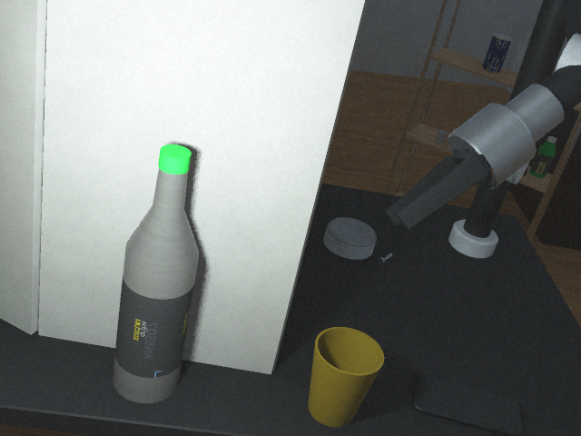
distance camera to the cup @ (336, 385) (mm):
781
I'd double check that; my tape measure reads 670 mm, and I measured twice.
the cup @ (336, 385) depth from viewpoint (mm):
670
